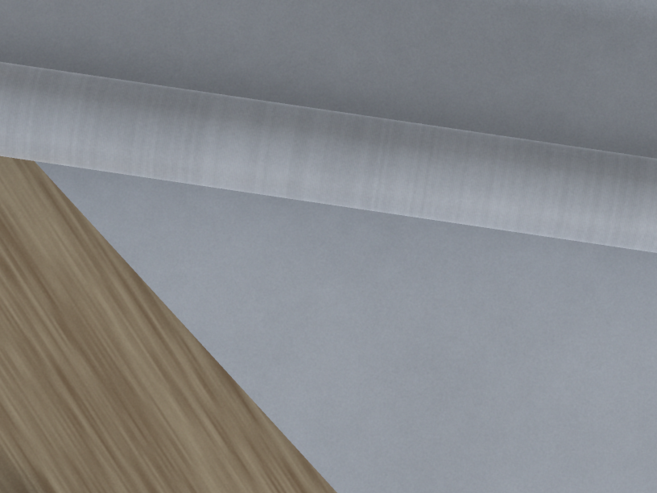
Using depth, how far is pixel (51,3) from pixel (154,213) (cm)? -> Measured in 3D, the distance from pixel (51,3) to pixel (154,213) is 6.4 centimetres.
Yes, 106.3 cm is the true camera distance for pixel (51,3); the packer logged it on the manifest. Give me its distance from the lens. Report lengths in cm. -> Pixel (51,3) is at a depth of 106.3 centimetres.
